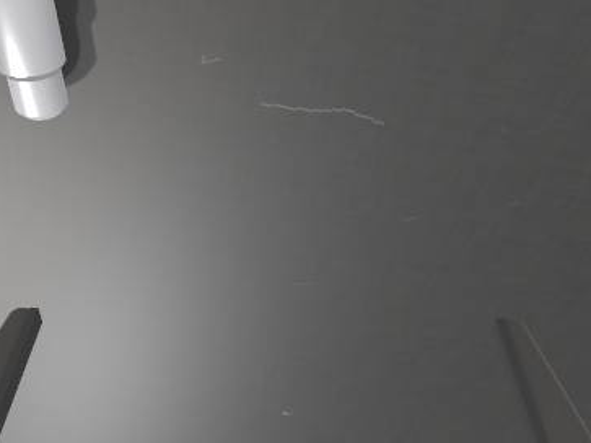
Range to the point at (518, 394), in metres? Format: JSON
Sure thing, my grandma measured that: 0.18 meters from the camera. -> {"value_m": 0.18}
